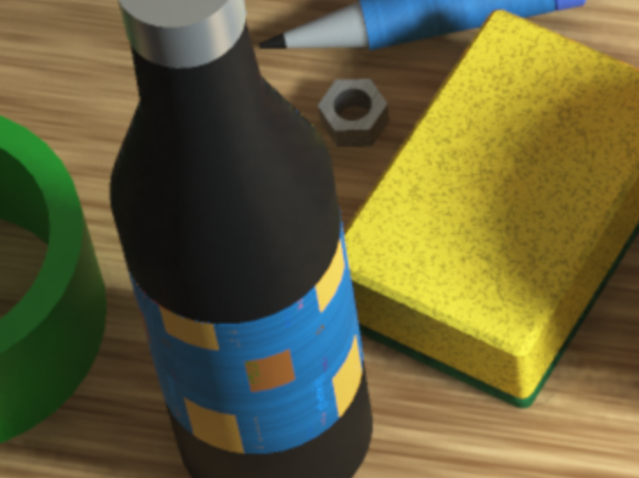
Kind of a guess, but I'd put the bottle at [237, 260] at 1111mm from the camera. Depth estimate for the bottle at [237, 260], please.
Estimated at 818mm.

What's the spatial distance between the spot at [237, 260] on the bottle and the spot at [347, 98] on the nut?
The distance is about 200mm.

